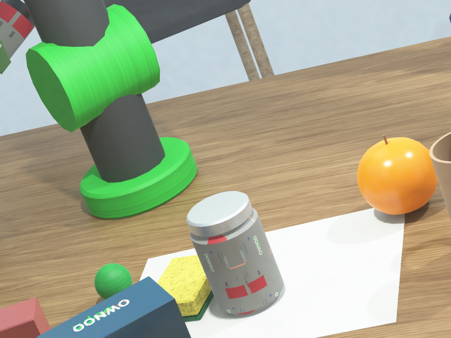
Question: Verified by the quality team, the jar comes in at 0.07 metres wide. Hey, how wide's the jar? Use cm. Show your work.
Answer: True size ≈ 7.0 cm, as given
There's nothing to calculate: the width is 7.0 cm.
